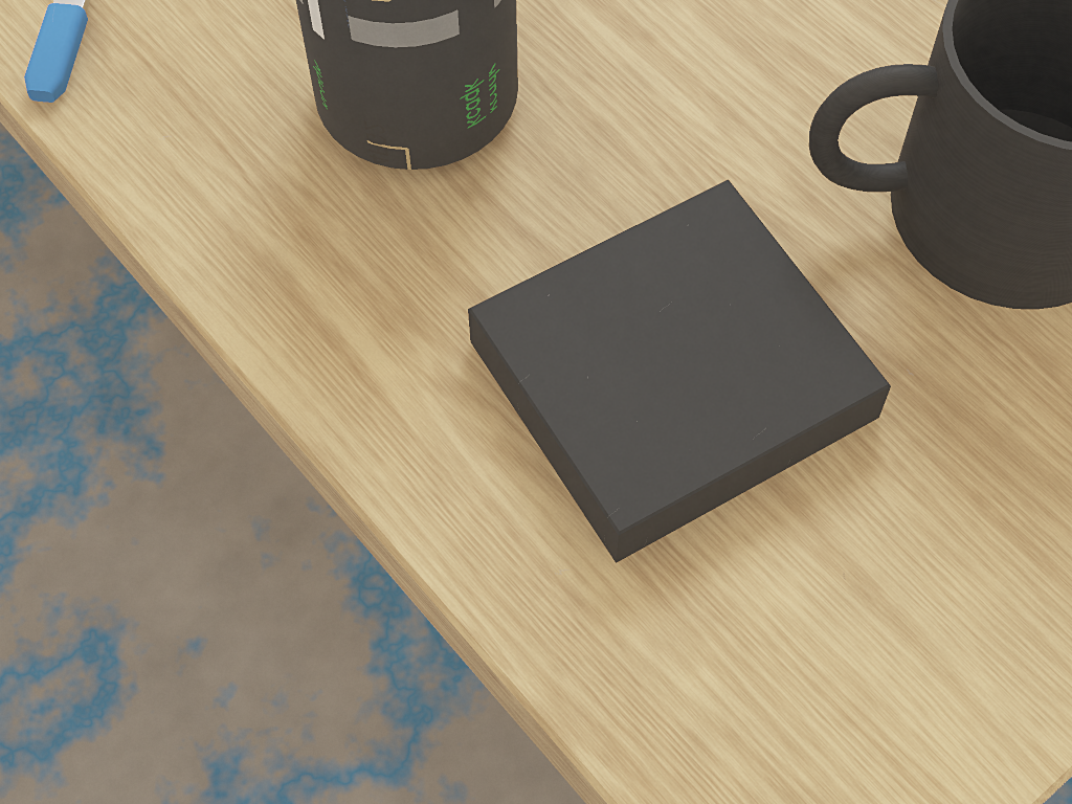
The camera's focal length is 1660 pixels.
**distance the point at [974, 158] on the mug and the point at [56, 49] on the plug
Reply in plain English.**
I'd say 34 cm.

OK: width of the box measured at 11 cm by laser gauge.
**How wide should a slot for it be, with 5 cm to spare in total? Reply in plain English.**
Going by the figure you gave, it's 16 cm.

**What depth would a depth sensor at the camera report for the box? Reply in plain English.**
Depth: 56 cm.

